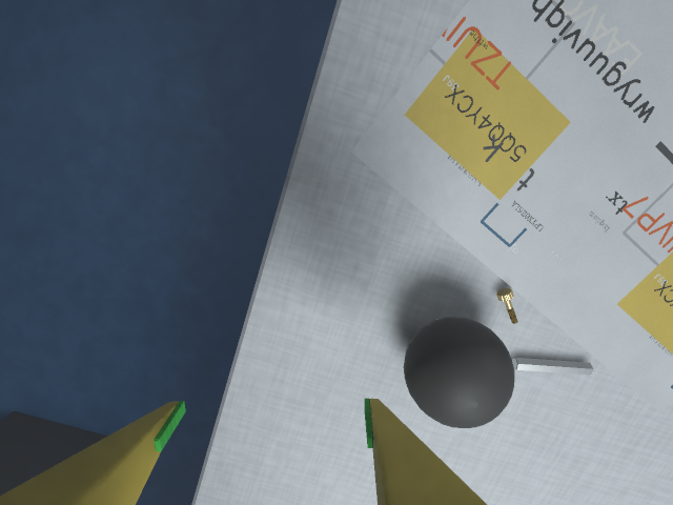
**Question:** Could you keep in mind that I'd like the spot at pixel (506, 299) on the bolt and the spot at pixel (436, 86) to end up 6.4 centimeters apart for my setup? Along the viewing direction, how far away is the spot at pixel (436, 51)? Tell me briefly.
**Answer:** 14.5 centimeters, roughly.

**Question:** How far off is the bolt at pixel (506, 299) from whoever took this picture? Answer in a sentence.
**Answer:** The bolt at pixel (506, 299) sits about 16.4 centimeters away.

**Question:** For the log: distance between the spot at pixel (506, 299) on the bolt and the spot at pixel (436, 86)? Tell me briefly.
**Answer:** About 9.9 centimeters.

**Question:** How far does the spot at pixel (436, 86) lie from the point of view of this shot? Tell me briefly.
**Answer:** 14.8 centimeters or so.

